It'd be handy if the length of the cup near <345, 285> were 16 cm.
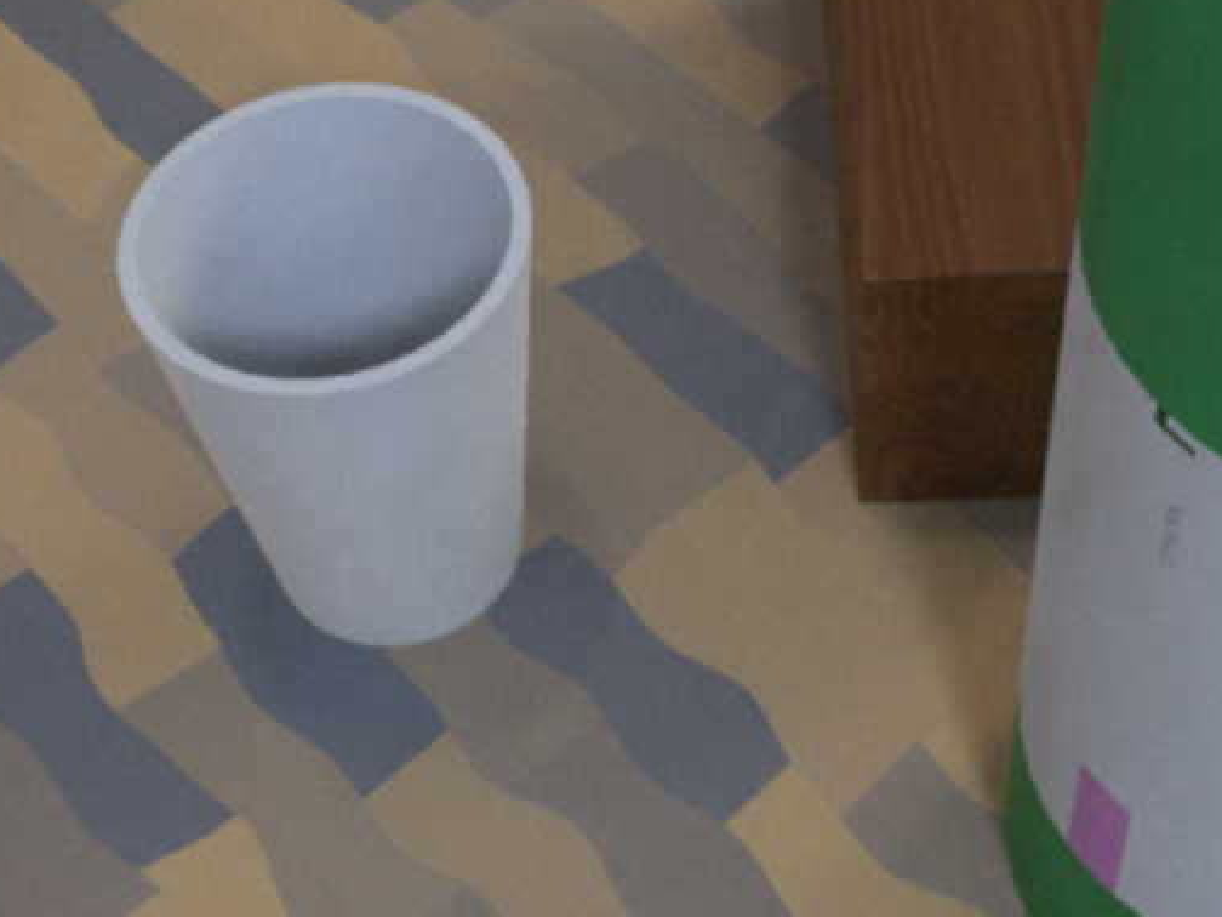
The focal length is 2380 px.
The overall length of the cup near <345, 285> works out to 10.4 cm.
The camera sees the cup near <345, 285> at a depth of 44.4 cm.
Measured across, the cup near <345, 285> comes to 6.2 cm.
